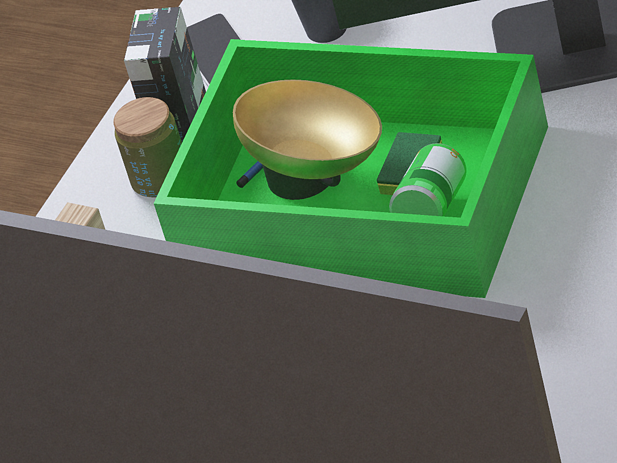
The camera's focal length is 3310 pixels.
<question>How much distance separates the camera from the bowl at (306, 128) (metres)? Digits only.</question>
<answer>4.09</answer>
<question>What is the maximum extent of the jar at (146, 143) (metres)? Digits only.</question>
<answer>0.11</answer>
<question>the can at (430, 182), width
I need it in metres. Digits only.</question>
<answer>0.06</answer>
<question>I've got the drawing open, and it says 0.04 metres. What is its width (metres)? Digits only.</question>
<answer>0.04</answer>
